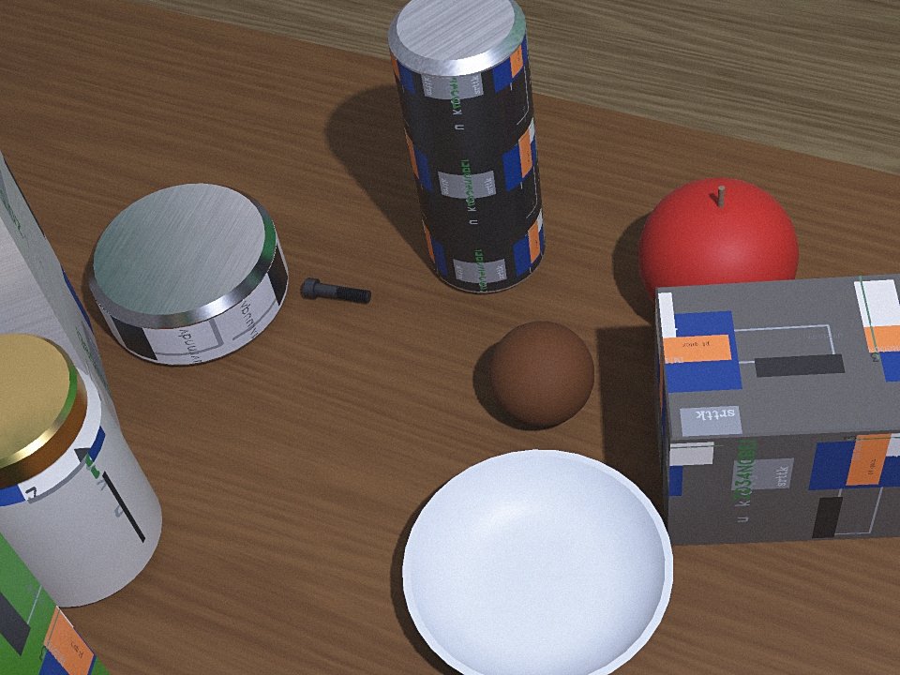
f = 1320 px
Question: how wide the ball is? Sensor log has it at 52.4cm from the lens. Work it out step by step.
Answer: Depth: about 52.4 cm (given)
Opposite edges: (488, 374), (593, 374)
Size in pixels = 593 - 488 = 105 px
Physical size = depth * size in pixels / focal length = 52.4 * 105 / 1320 = 4.2 cm
